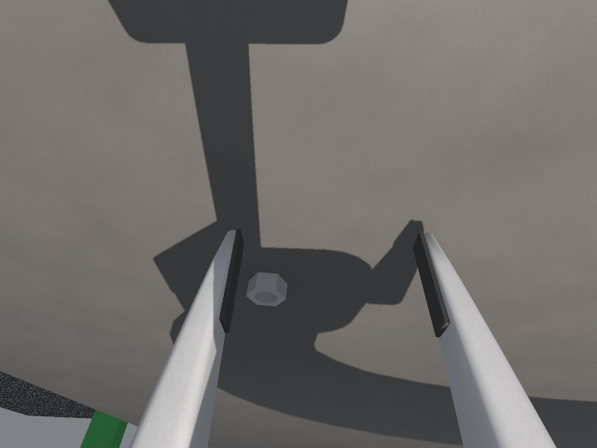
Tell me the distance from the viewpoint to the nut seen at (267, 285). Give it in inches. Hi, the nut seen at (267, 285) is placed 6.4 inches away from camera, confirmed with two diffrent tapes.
6.4 inches

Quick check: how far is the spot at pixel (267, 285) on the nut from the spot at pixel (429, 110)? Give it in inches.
Around 4.1 inches

